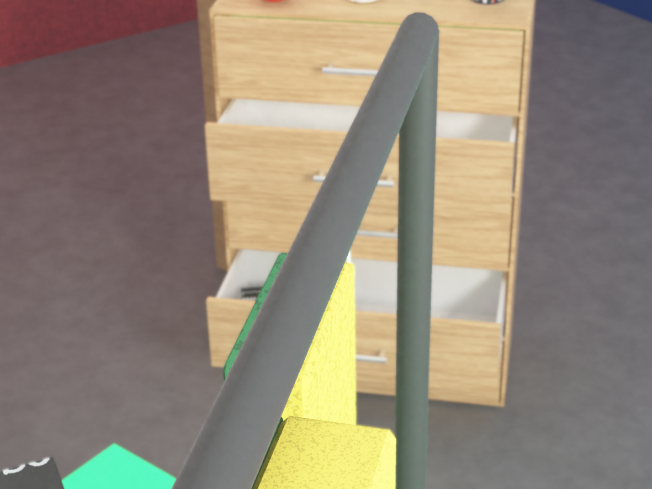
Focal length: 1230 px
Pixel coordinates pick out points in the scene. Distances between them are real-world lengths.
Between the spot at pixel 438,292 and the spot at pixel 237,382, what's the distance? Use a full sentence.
The direct distance between the spot at pixel 438,292 and the spot at pixel 237,382 works out to 214.6 cm.

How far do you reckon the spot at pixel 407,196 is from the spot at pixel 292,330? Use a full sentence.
The direct distance between the spot at pixel 407,196 and the spot at pixel 292,330 works out to 25.8 cm.

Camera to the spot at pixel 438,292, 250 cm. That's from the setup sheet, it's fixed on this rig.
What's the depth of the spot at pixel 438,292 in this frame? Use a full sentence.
The range from the camera to the spot at pixel 438,292 is 250 cm.

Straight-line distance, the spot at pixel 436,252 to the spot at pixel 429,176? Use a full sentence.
The segment joining the spot at pixel 436,252 and the spot at pixel 429,176 has a length of 176.8 cm.

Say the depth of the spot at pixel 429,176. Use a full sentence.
The depth of the spot at pixel 429,176 is 59.8 cm.

